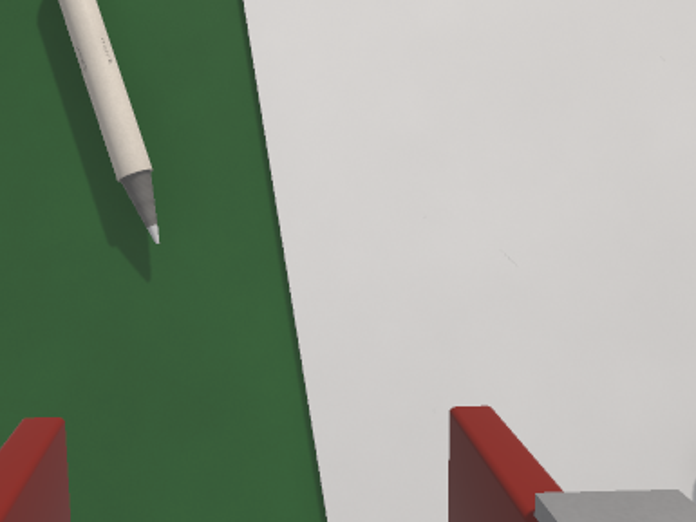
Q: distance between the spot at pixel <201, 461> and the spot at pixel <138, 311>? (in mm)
45
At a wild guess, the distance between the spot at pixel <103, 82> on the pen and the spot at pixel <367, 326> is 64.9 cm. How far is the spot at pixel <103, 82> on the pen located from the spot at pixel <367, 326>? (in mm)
100
